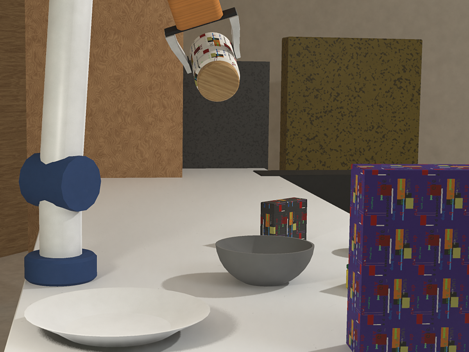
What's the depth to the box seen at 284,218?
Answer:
1.469 m from the camera.
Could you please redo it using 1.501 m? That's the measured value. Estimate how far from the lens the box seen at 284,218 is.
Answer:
The depth is 1.501 m.
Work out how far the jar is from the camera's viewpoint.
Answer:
That's 1.436 m.
